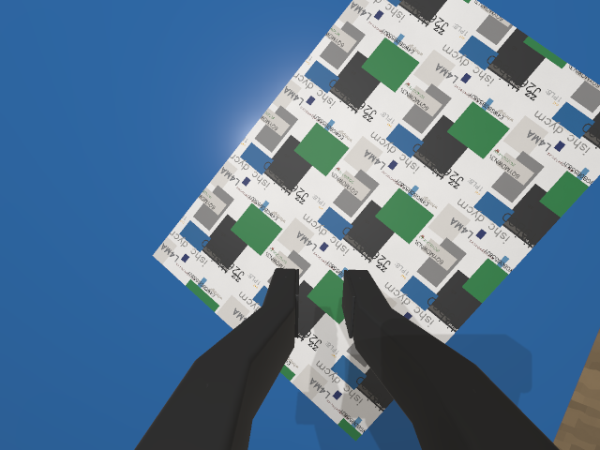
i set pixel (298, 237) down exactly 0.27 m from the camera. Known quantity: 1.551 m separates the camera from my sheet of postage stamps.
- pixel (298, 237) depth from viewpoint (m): 0.27
